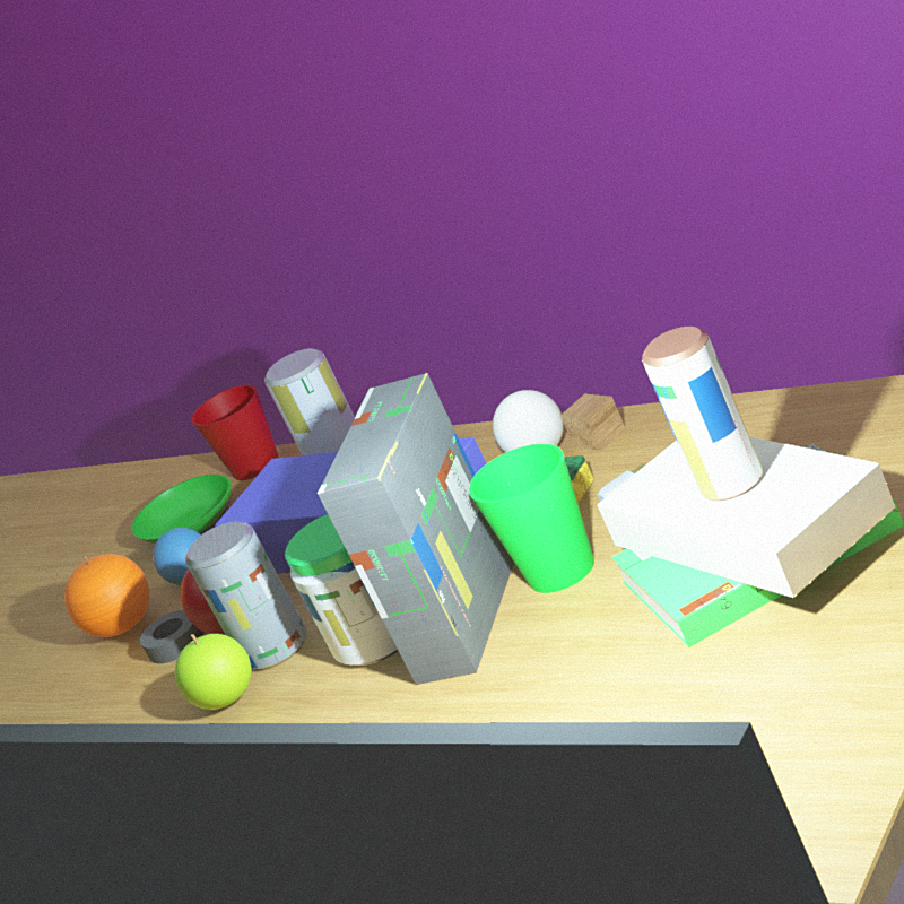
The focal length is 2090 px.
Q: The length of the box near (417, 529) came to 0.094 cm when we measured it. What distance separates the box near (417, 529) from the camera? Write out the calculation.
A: 0.094 cm can't be right, so I'll go by the picture.
Physical size ≈ 23.0 cm
Opposite edges: (360, 408), (480, 659)
Size in the image = sqrt((480 - 360)^2 + (659 - 408)^2) = 278 px
Depth = focal length * physical size / size in the image = 2090 * 23.0 / 278 = 172.9 cm
